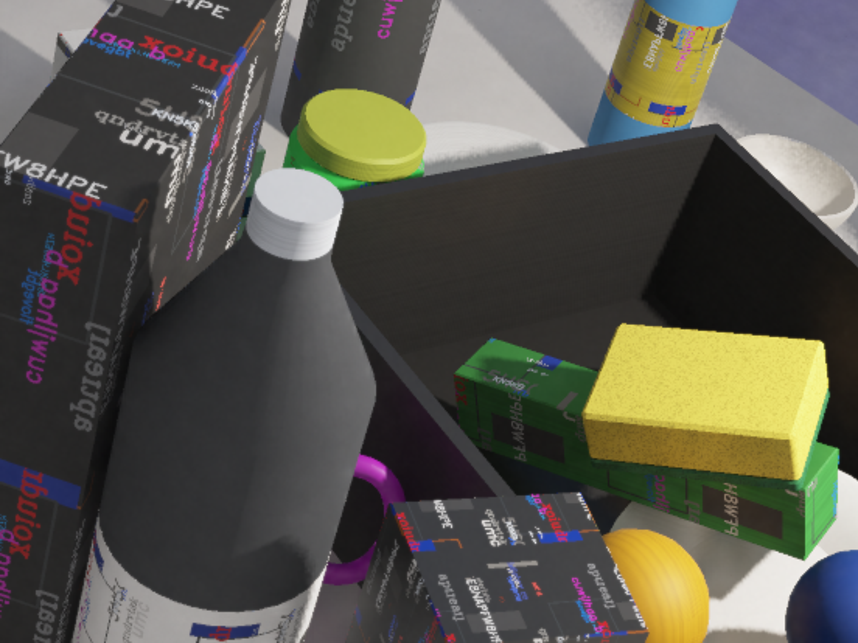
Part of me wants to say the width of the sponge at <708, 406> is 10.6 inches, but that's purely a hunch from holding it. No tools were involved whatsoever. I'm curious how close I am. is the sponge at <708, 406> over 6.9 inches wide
no
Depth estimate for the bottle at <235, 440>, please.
28.5 inches
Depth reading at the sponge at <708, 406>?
38.7 inches
